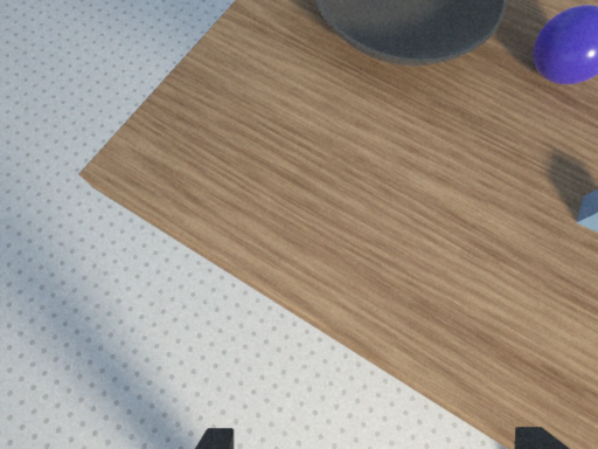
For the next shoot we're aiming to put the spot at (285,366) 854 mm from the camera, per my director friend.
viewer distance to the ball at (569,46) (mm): 304
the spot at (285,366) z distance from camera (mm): 1061
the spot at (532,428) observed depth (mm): 99
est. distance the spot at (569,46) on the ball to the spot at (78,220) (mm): 1231
